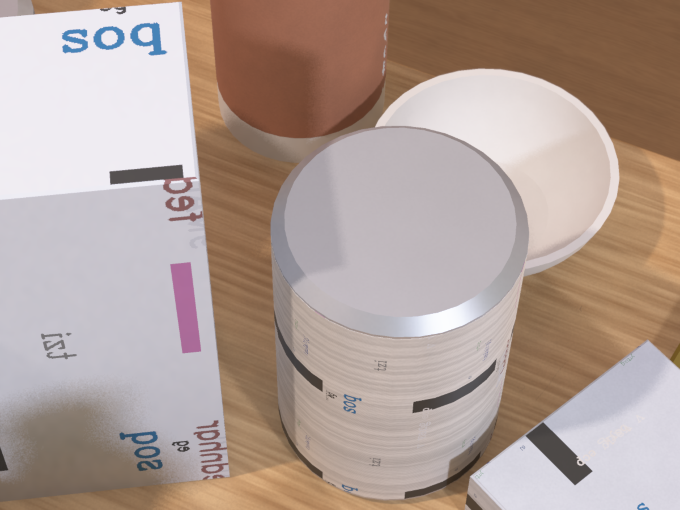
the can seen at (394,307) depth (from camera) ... 0.45 m
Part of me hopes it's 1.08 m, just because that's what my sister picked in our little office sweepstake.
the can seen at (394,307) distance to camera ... 0.45 m
